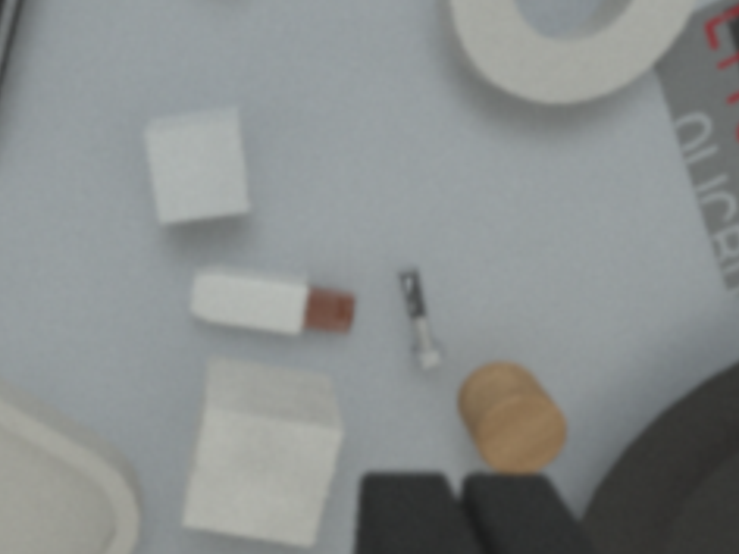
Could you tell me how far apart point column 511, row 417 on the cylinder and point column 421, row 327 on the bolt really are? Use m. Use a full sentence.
The direct distance between point column 511, row 417 on the cylinder and point column 421, row 327 on the bolt works out to 0.038 metres.
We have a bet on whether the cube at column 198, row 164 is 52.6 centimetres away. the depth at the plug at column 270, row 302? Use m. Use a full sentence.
Along the camera's viewing axis, the plug at column 270, row 302 is 0.261 metres out.
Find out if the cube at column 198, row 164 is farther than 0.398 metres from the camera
no
